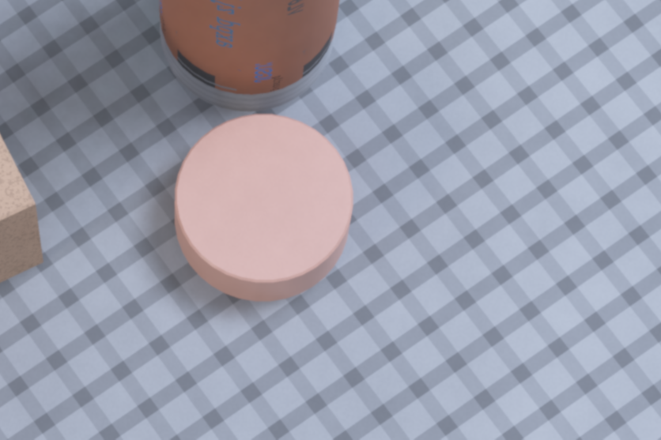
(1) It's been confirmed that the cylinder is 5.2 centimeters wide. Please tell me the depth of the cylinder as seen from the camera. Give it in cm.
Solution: 89.1
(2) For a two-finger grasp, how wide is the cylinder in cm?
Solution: 5.2
